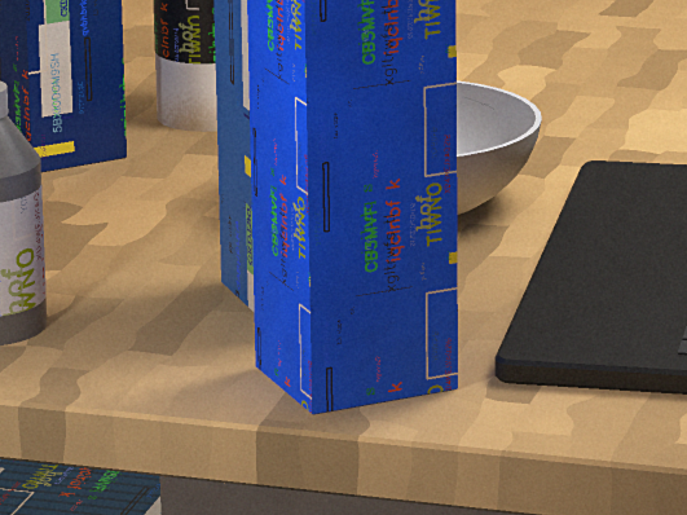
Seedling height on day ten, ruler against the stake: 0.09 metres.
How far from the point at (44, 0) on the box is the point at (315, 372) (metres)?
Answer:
0.4 metres.
